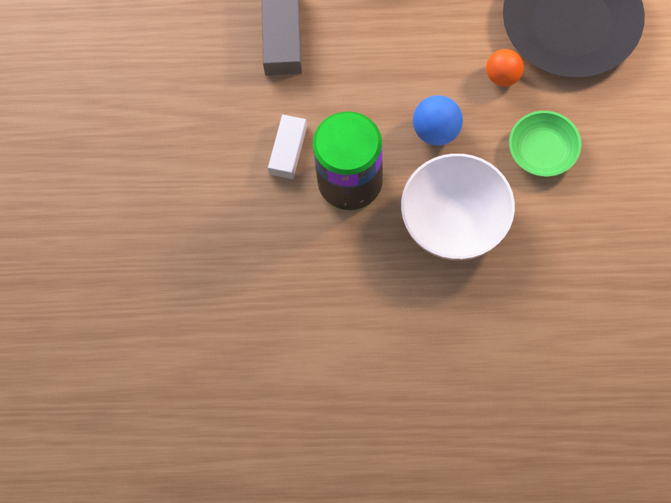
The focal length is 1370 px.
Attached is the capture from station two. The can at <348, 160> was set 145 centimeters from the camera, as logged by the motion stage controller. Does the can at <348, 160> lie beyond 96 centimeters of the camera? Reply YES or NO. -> YES
